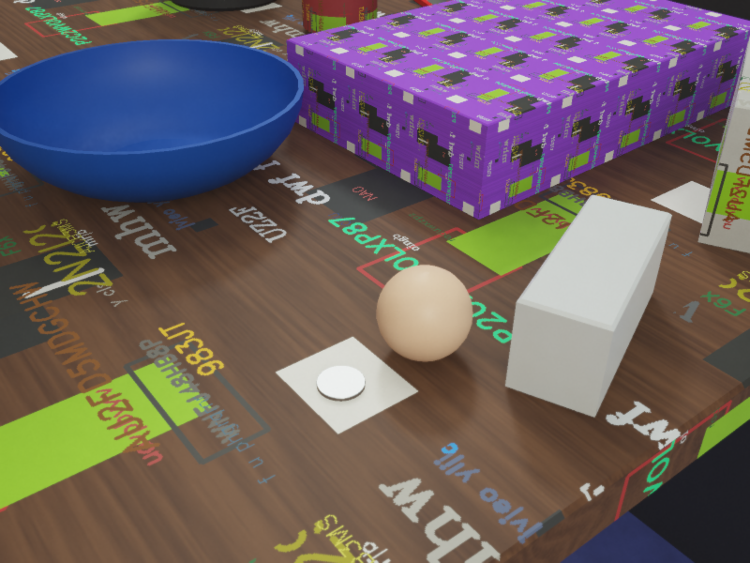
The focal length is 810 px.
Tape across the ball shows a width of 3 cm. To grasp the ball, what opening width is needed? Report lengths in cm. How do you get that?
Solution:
Physical size = 3.0 cm (given)
There's nothing to calculate: the width is 3.0 cm.
